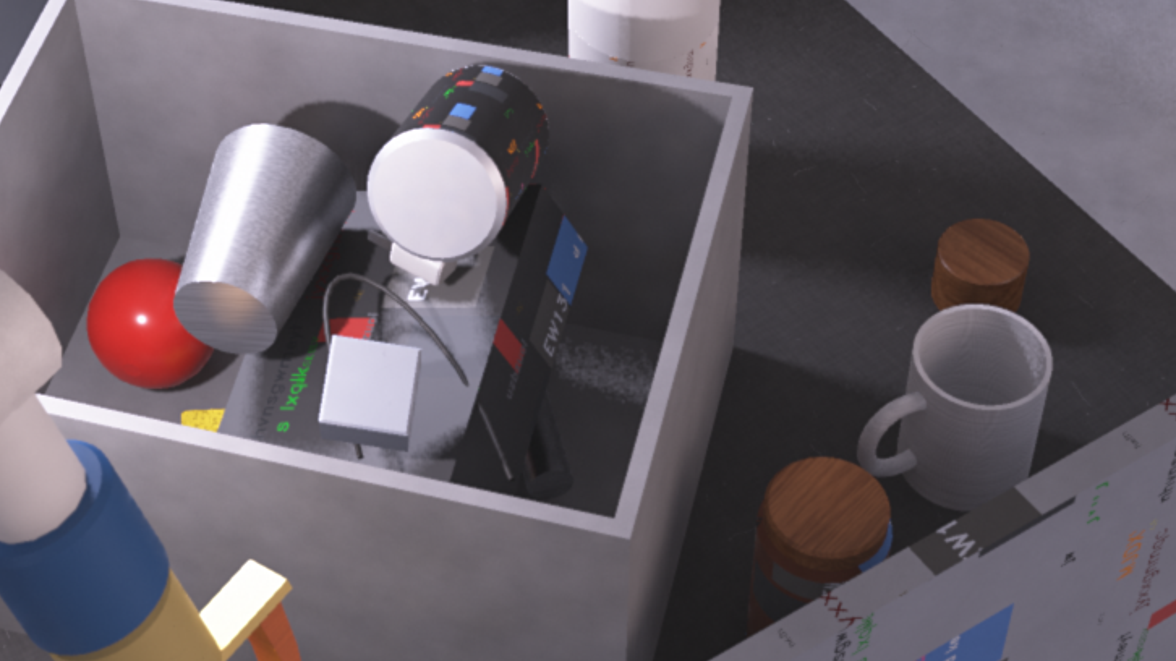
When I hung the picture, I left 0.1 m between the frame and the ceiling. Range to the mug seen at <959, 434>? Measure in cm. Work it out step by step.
Real size ≈ 11.4 cm
Opposite edges: (925, 498), (1009, 312)
Size in the image = √((1009 - 925)² + (498 - 312)²) = 204 px
Focal length ≈ 2510 px
Depth = focal length · real size / size in the image = 2510 · 11.4 / 204 = 140.3 cm
